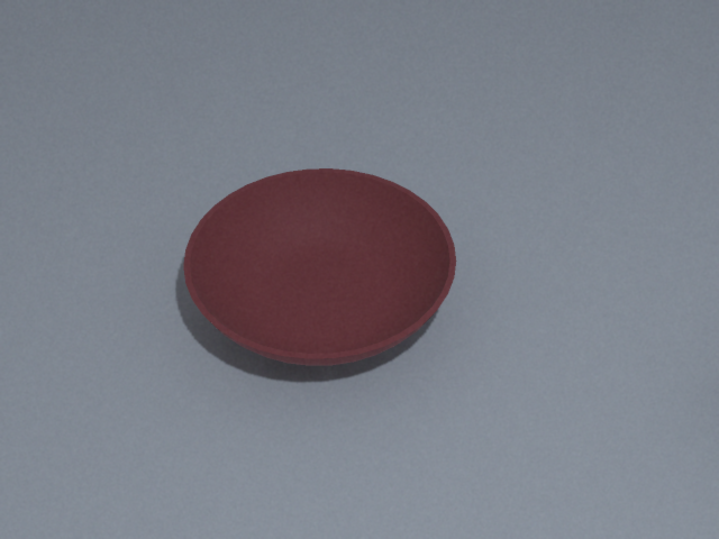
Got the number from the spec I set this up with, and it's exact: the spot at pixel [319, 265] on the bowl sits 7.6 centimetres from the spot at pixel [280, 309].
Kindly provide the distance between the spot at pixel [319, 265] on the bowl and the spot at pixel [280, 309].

7.6 centimetres

